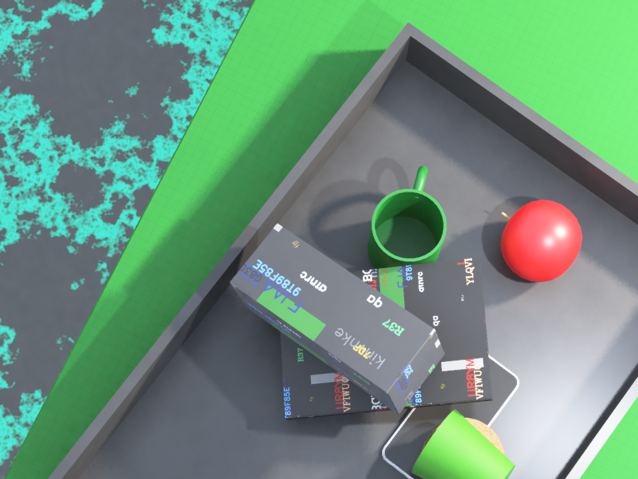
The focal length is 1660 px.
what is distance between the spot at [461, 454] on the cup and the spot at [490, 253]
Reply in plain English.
Going straight from the spot at [461, 454] on the cup to the spot at [490, 253] covers 24 cm.

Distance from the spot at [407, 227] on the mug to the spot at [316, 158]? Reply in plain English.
The spot at [407, 227] on the mug and the spot at [316, 158] are 12 cm apart.

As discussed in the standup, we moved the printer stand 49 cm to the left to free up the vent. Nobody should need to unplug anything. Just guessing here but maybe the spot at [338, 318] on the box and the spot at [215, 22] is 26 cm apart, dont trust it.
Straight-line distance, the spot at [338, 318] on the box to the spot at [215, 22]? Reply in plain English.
The spot at [338, 318] on the box and the spot at [215, 22] are 122 cm apart.

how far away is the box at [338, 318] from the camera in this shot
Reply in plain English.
The z-distance from the camera to the box at [338, 318] is 153 cm.

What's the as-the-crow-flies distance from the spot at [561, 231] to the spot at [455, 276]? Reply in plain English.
Measured point to point, the spot at [561, 231] and the spot at [455, 276] are 12 cm apart.

